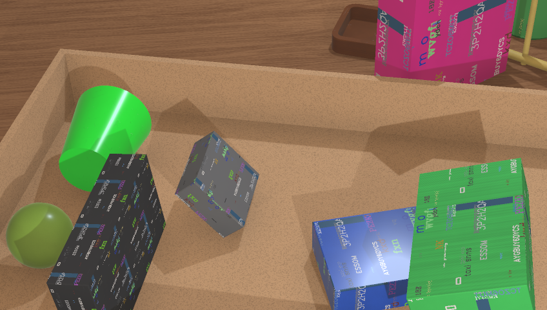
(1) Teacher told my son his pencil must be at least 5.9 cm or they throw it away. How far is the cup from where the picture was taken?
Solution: About 95.5 cm
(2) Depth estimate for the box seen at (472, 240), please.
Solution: About 78.5 cm
